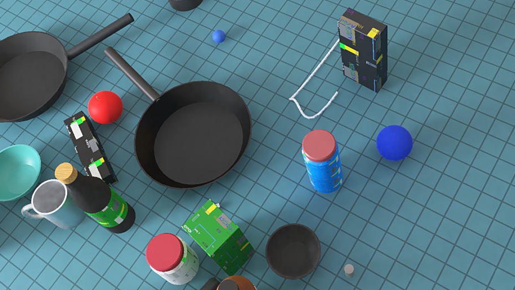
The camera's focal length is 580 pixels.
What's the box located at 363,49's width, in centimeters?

9.2

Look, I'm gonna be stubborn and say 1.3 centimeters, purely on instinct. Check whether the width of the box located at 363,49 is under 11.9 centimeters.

Yes.

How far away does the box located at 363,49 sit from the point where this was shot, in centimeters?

106.1

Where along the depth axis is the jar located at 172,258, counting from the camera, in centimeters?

95.6

